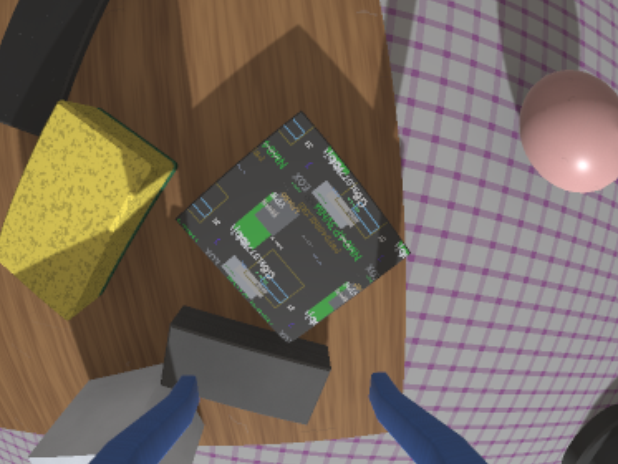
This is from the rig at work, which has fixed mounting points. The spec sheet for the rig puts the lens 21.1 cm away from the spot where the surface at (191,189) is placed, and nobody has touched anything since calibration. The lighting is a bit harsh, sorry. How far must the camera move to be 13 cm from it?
8.1 cm

